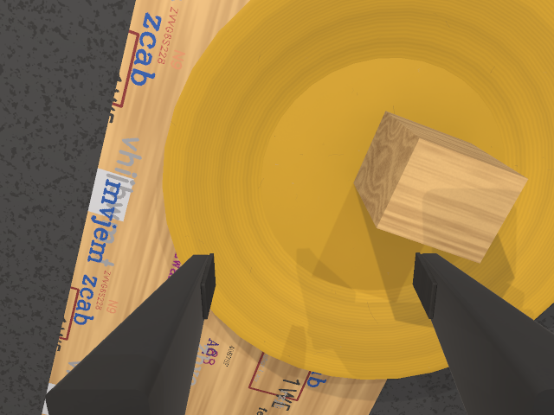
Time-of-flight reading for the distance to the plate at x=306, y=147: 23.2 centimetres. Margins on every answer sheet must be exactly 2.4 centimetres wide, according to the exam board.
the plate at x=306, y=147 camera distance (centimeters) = 23.2
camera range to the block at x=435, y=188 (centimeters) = 18.2
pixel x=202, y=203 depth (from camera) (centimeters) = 23
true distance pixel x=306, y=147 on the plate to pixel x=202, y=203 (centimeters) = 5.5
